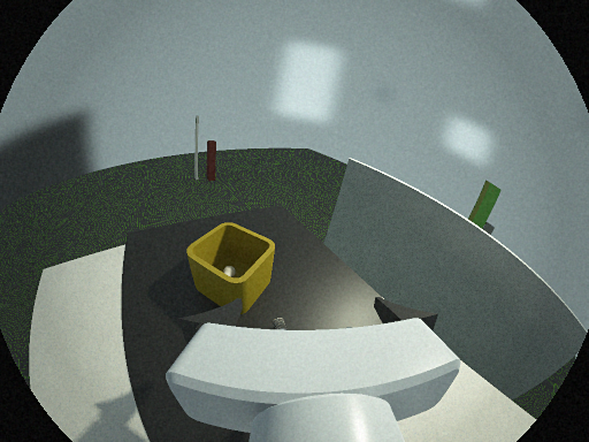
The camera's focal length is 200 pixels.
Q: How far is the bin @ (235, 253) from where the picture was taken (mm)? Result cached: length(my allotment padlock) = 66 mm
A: 324 mm
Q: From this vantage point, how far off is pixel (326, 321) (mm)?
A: 257 mm
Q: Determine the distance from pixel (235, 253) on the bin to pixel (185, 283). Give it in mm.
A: 101 mm
